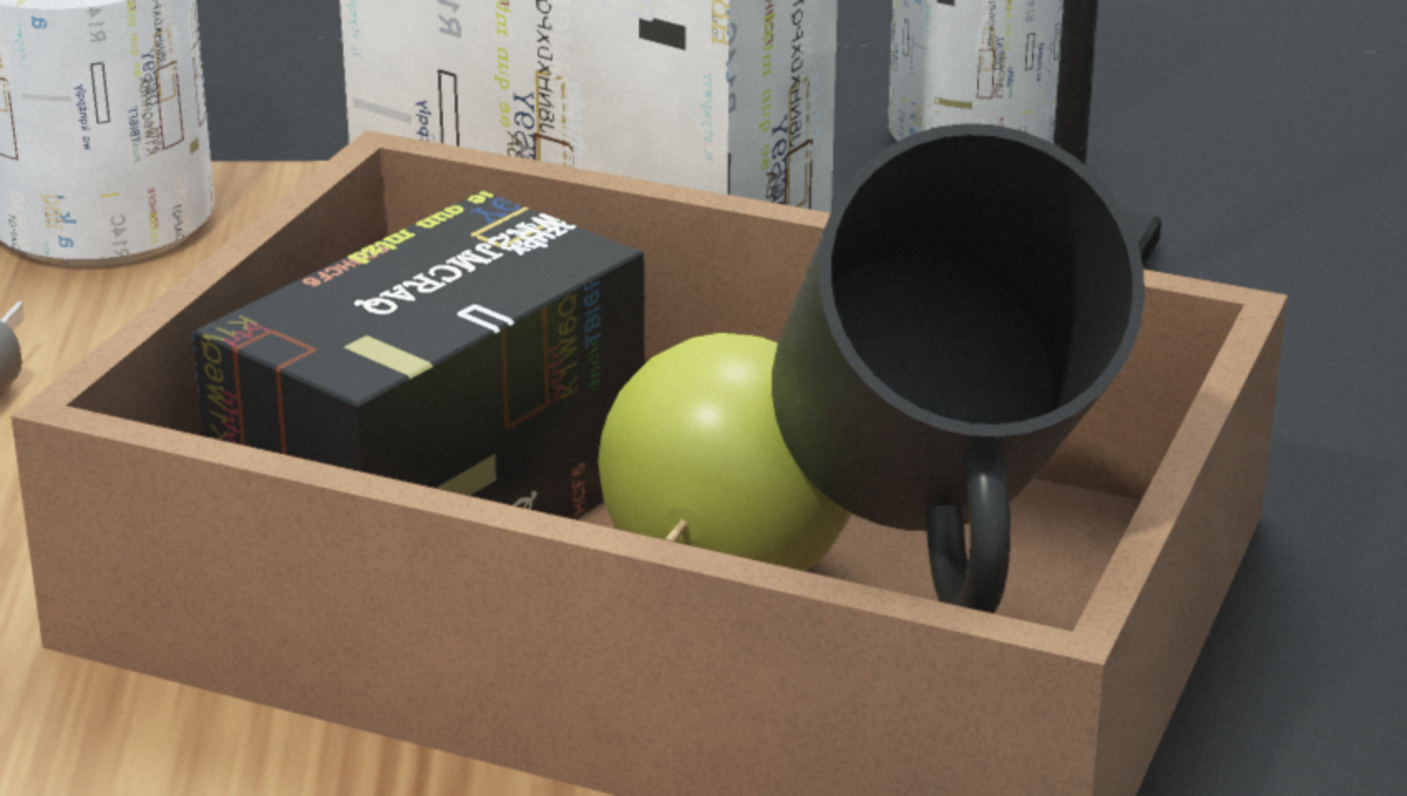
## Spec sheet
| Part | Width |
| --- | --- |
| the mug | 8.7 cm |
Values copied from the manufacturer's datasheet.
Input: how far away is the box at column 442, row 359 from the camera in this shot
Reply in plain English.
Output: The camera is 89.9 cm from the box at column 442, row 359.
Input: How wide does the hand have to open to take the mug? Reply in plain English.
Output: 8.7 cm
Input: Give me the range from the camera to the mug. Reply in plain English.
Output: 90.6 cm.
